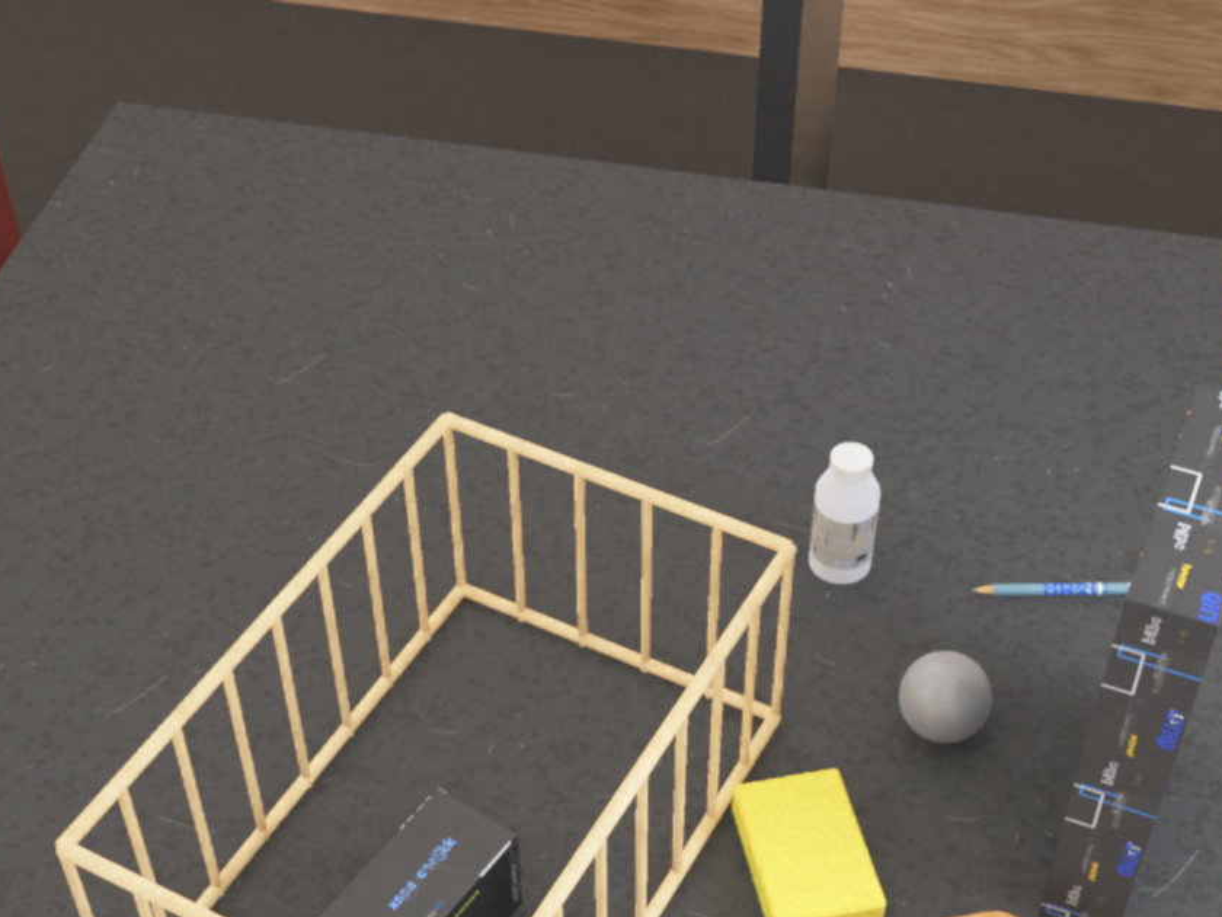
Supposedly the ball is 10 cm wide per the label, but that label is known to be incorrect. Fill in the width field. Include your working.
Depth ≈ 132.9 cm
Edge pixels: (899, 696), (991, 696)
Span in pixels = 991 - 899 = 92 px
Focal length ≈ 1940 px
Real span = depth × span in pixels / focal length = 132.9 × 92 / 1940 = 6.3 cm
